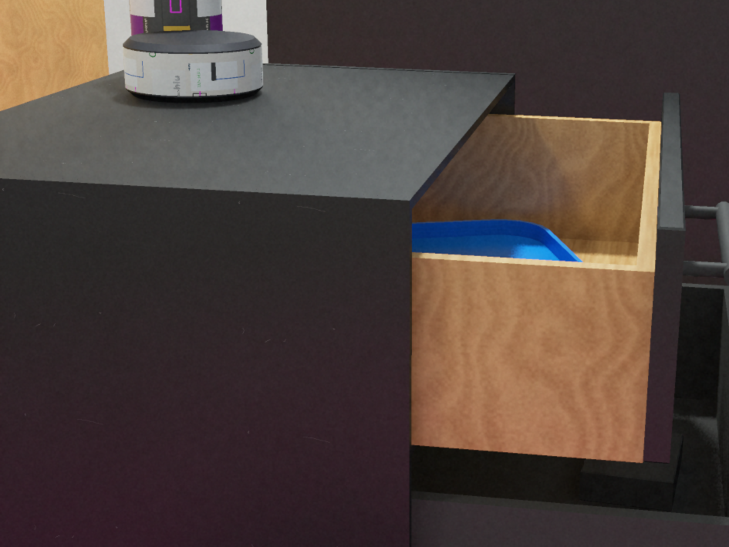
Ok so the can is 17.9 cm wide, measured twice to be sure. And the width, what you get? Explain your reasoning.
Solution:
True size ≈ 17.9 cm (your figure)
Answer: 17.9 cm
